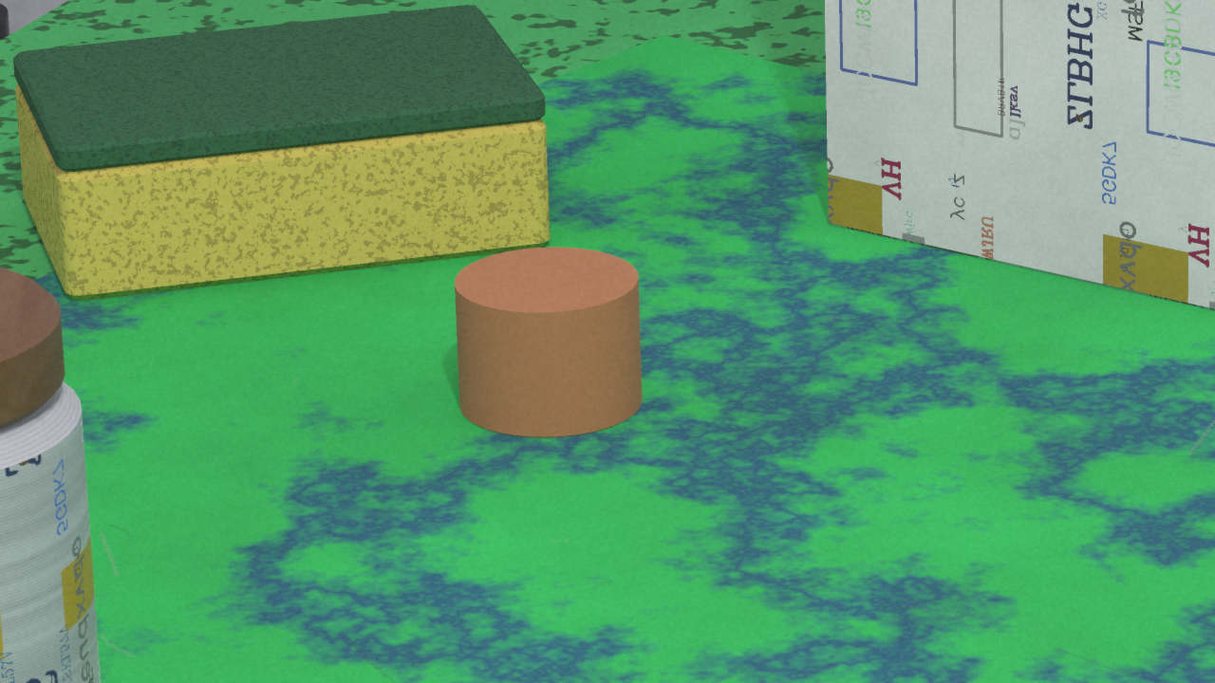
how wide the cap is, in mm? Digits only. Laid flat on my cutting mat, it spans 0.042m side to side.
42

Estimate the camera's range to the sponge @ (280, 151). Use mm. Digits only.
1339

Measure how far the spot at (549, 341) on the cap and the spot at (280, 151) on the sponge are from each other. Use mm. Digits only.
128

